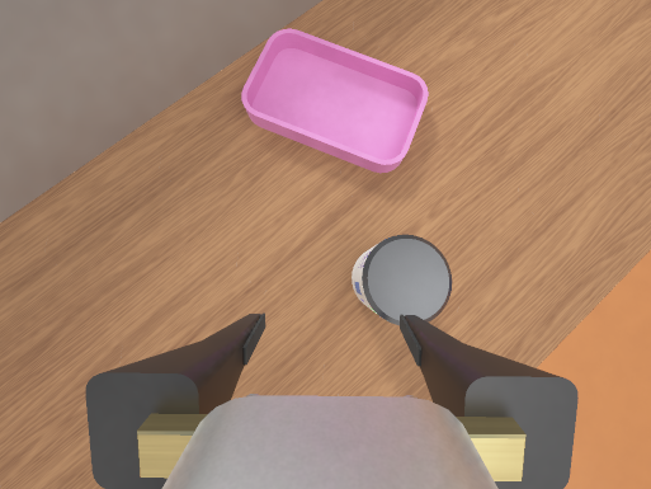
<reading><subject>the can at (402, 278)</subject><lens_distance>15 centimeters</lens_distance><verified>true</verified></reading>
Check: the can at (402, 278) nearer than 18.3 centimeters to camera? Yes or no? Yes
